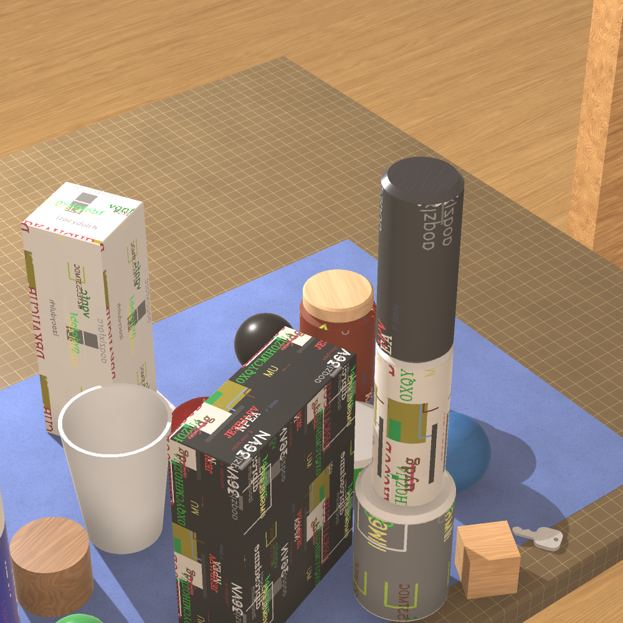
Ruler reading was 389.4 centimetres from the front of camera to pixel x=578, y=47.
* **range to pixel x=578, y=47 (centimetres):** 389.4
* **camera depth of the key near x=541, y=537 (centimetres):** 130.7
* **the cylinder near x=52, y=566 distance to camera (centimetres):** 121.9
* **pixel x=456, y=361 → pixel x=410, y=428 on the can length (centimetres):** 36.8
